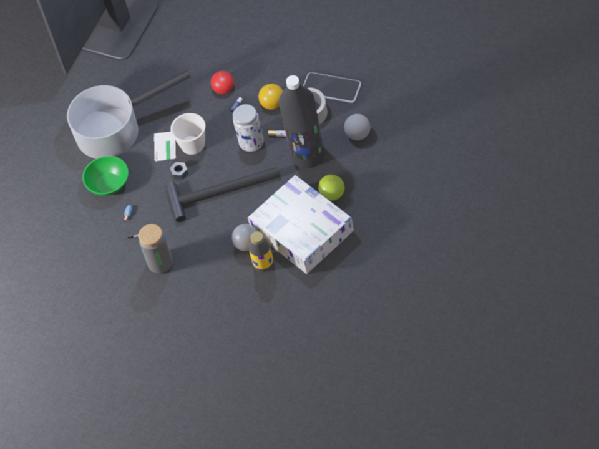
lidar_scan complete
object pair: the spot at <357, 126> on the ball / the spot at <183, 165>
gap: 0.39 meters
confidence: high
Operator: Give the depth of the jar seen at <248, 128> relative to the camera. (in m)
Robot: 4.11
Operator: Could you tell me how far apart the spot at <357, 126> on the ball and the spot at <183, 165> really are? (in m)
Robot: 0.39
